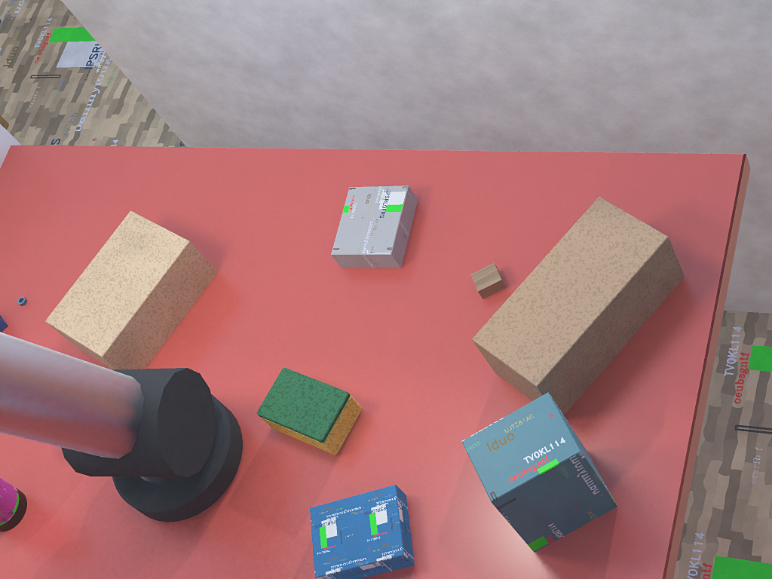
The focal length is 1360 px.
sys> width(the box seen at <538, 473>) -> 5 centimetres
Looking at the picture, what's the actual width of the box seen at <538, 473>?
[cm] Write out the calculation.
Real size ≈ 5.0 cm (your figure)
There's nothing to calculate: the width is 5.0 cm.
